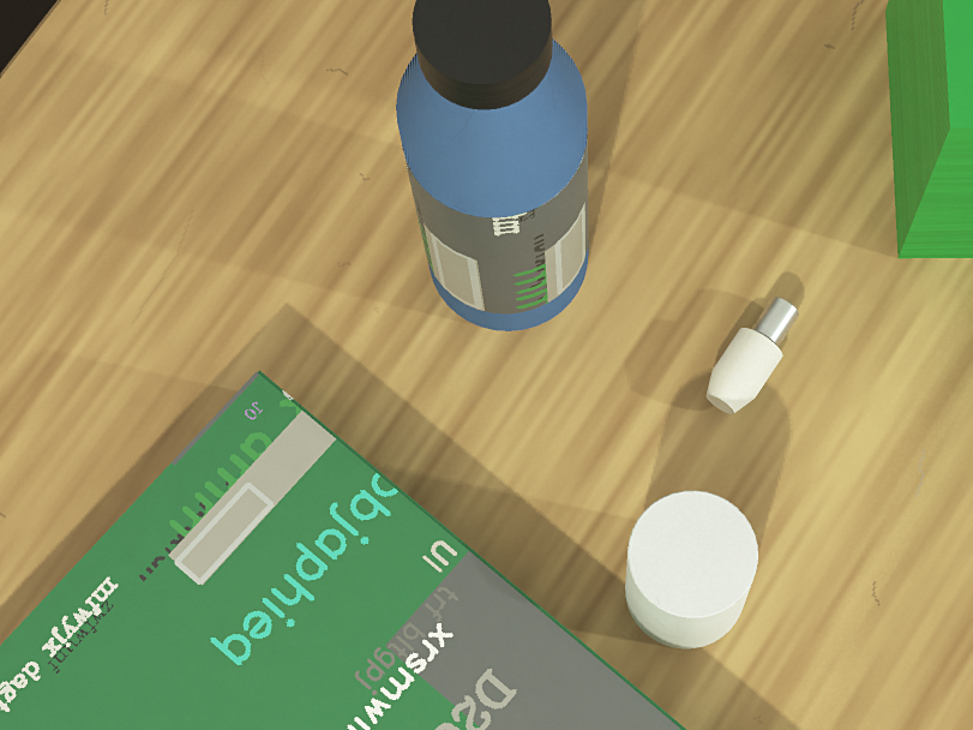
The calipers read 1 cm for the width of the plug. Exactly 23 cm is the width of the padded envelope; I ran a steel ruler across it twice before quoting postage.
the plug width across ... 1 cm.
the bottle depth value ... 34.4 cm.
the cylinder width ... 2.3 cm.
